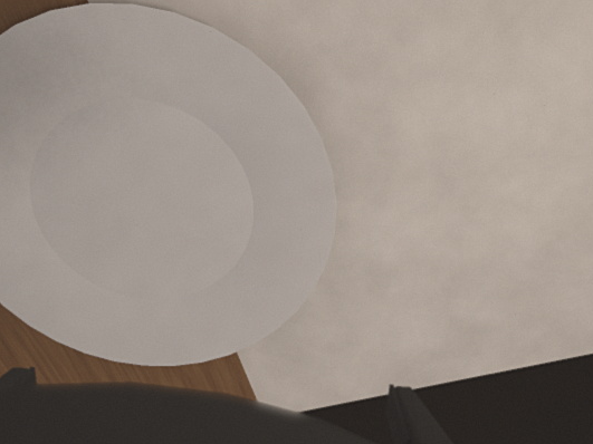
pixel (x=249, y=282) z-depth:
38.3 centimetres
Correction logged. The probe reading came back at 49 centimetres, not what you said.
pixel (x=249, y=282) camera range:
49 centimetres
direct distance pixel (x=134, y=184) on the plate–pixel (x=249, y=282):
13.4 centimetres
